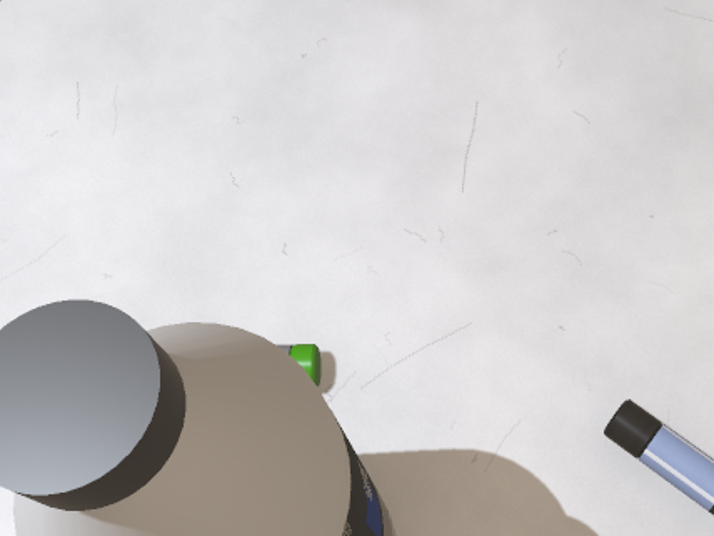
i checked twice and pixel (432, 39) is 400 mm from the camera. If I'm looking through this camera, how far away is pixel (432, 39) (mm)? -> 400 mm
